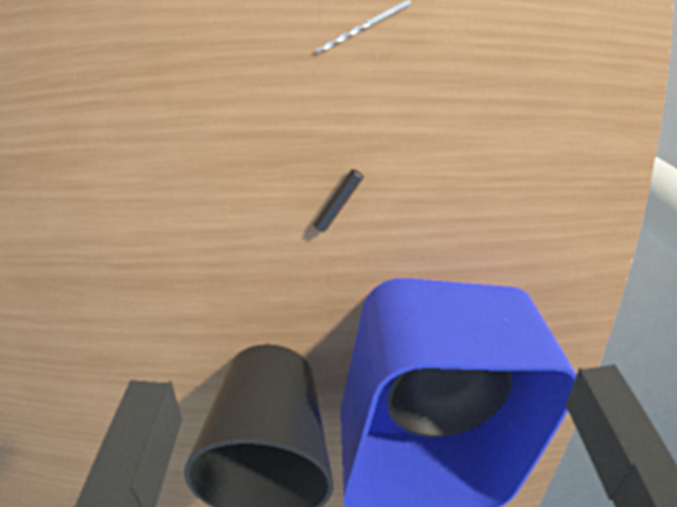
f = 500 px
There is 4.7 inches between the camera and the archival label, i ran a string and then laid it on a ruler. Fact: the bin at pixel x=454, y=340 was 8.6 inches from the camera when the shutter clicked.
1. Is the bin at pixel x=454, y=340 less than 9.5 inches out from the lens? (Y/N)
Y
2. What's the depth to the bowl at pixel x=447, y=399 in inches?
It's 11.8 inches away.
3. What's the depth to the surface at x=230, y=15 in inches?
Depth: 7.7 inches.
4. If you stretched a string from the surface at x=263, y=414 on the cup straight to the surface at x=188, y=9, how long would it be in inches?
Straight line: 7.3 inches.
